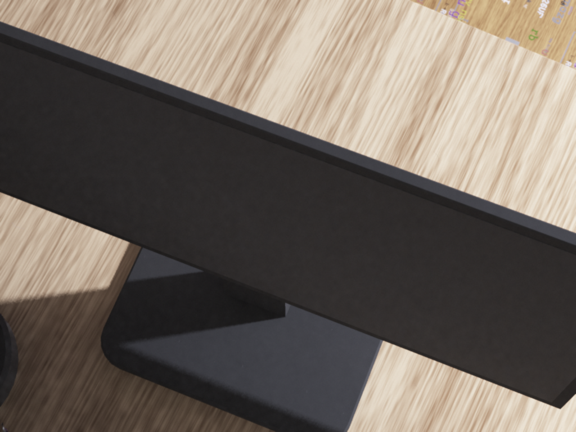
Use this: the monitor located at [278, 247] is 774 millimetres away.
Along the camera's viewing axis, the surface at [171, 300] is 958 millimetres out.
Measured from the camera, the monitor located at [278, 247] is 774 millimetres away.
